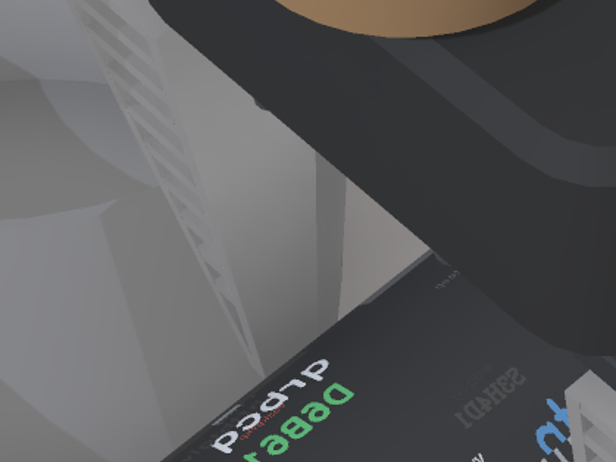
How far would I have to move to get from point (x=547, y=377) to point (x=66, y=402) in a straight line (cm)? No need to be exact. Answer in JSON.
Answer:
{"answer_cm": 21}
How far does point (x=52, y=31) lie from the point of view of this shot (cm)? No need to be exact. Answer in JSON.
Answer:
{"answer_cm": 73}
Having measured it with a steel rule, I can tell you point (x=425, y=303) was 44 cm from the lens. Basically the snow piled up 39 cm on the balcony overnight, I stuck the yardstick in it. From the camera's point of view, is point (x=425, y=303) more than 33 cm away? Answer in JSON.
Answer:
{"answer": true}
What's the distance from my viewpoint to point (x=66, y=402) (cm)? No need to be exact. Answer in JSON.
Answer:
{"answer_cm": 63}
